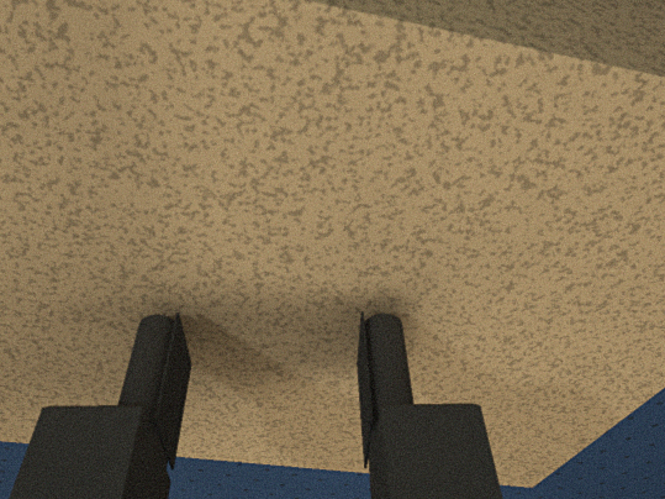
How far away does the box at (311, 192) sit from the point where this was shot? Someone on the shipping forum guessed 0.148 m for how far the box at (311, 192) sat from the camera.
0.116 m
